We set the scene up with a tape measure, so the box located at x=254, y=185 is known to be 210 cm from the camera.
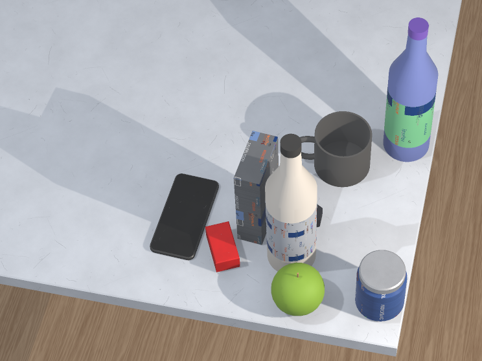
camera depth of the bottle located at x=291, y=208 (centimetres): 205
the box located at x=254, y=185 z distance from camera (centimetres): 210
